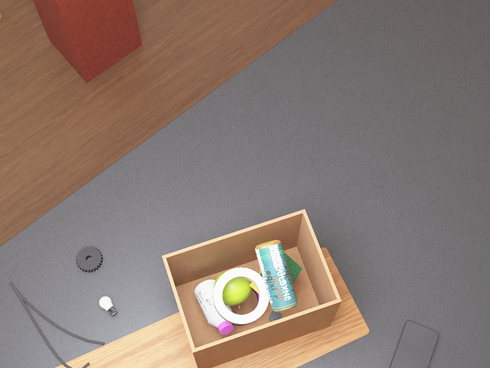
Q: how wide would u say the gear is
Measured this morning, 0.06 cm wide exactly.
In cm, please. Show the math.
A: 0.06 cm can't be right, so I'll go by the picture.
Distance ≈ 177.2 cm
Edge pixels: (78, 266), (100, 252)
Apparent span = √((100 - 78)² + (266 - 252)²) = 26 px
Focal length ≈ 800 px
Physical span = distance · apparent span / focal length = 177.2 · 26 / 800 = 5.8 cm
